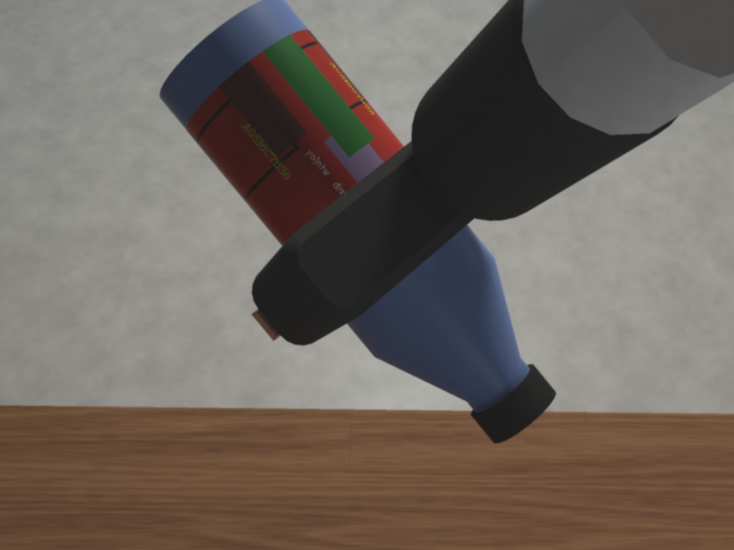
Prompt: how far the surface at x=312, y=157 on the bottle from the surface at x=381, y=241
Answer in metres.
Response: about 0.092 m

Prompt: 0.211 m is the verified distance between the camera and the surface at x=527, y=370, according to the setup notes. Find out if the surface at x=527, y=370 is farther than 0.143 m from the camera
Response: yes

